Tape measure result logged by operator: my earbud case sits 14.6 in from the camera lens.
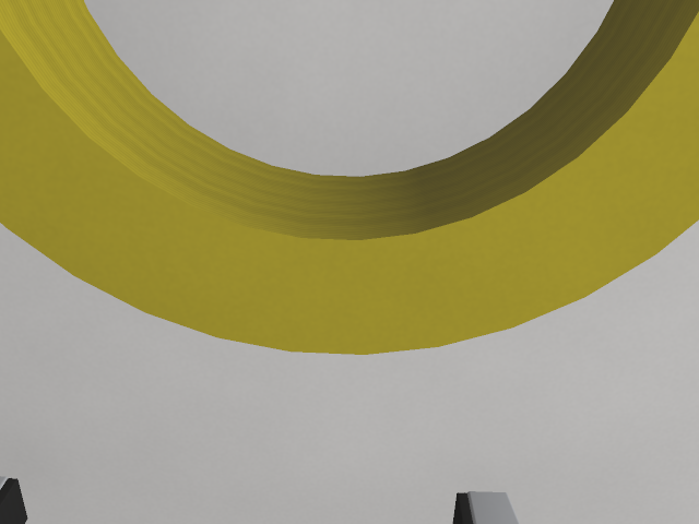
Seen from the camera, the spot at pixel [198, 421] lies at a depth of 4.7 in.
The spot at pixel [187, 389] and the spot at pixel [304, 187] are 1.8 in apart.
